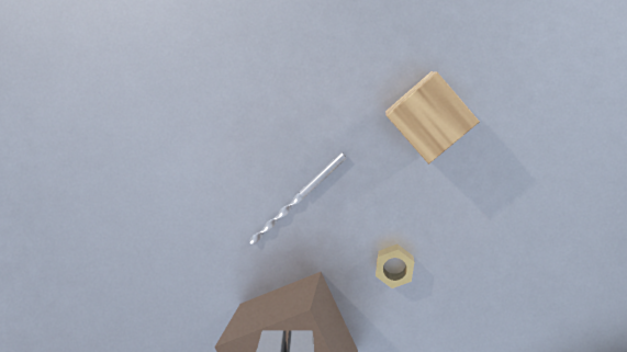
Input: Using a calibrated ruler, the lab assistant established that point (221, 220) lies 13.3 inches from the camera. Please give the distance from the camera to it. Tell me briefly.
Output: From what you told me, 13.3 inches.
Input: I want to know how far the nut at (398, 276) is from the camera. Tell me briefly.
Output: 12.8 inches.
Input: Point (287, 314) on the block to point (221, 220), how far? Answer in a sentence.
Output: I get 3 inches.
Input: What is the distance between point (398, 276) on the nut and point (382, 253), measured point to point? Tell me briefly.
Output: 0.7 inches
